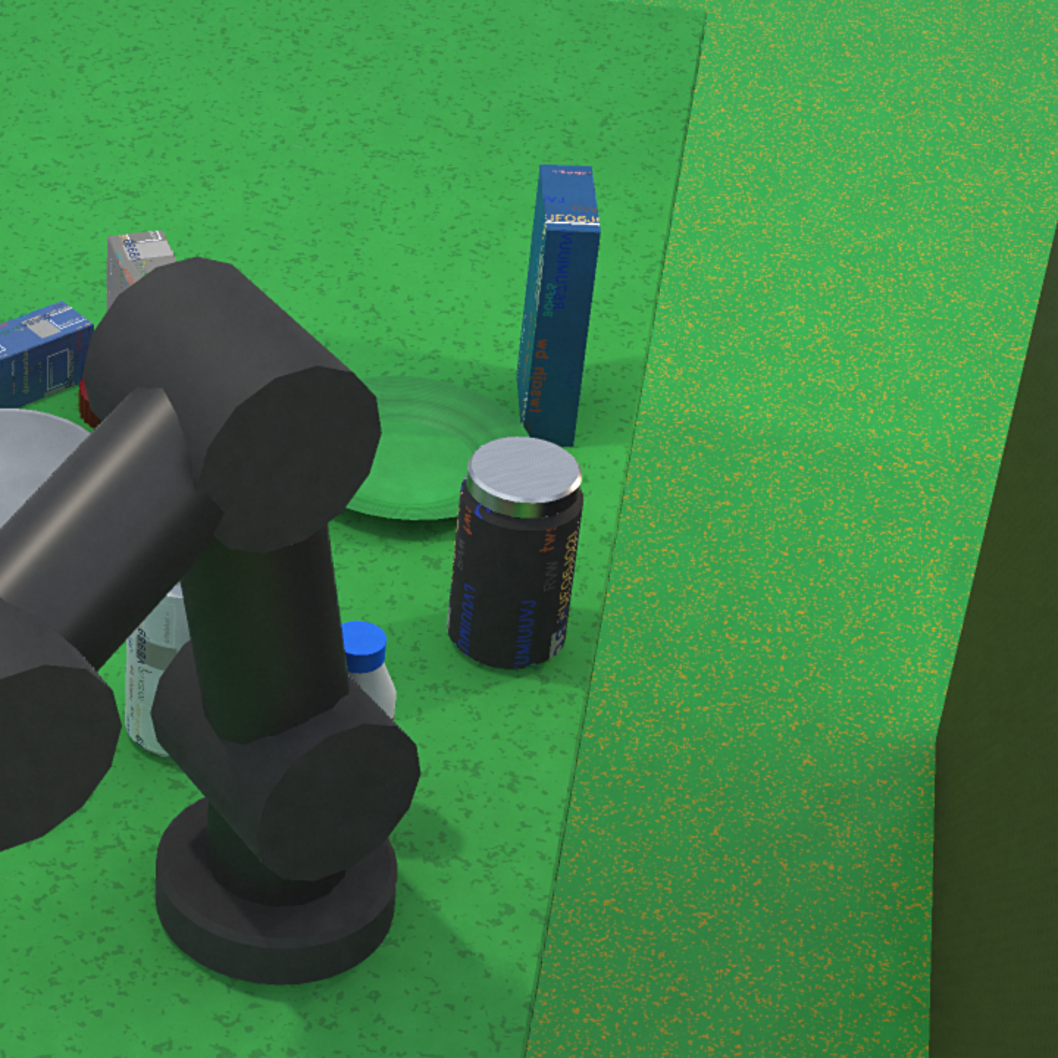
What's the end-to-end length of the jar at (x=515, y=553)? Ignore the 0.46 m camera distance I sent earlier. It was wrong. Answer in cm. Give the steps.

Depth: about 174.6 cm
Edges: (502, 668), (528, 439)
Span in the image = sqrt((528 - 502)^2 + (668 - 439)^2) = 230 px
Focal length: about 2890 px
Real span = depth * span in the image / focal length = 174.6 * 230 / 2890 = 13.9 cm
